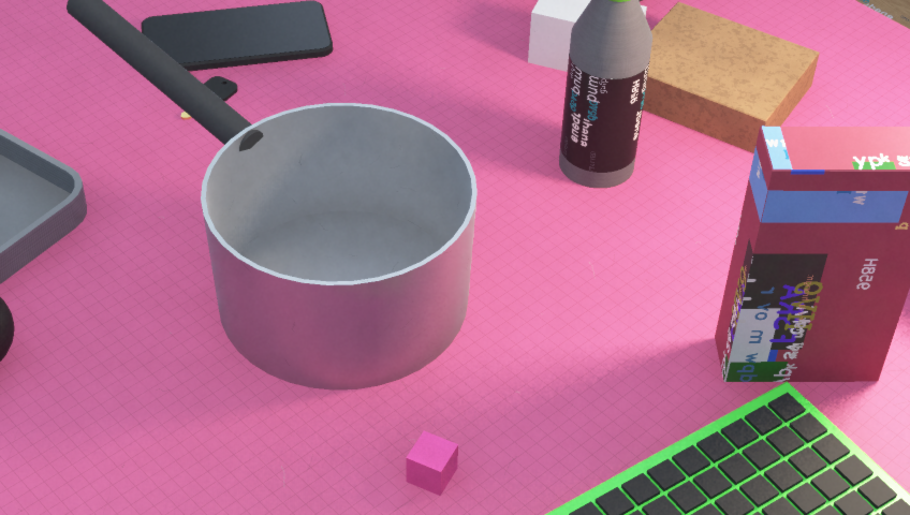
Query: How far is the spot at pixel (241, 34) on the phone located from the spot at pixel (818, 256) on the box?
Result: 524 mm.
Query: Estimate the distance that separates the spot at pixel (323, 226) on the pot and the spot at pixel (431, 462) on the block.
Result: 232 mm.
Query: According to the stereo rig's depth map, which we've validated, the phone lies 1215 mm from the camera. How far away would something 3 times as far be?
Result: 3645 mm.
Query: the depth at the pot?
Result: 1058 mm.
